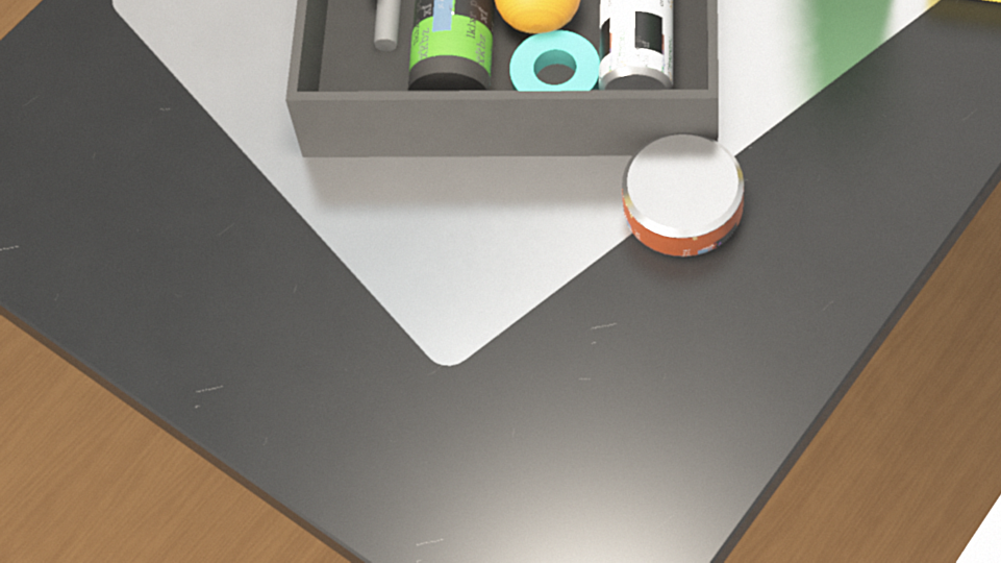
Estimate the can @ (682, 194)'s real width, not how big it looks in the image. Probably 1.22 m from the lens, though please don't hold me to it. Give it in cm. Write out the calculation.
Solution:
Depth: about 148.6 cm
Endpoints: (622, 194), (743, 194)
Span in the image = 743 - 622 = 121 px
Focal length: about 2140 px
Real span = depth * span in the image / focal length = 148.6 * 121 / 2140 = 8.4 cm
